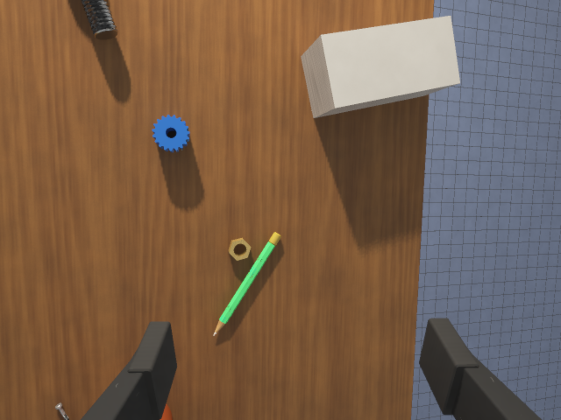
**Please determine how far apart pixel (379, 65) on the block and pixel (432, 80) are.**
56 millimeters

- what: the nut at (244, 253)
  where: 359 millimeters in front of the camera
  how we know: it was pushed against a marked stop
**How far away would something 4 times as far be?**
1436 millimeters

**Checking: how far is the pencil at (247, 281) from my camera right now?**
360 millimeters

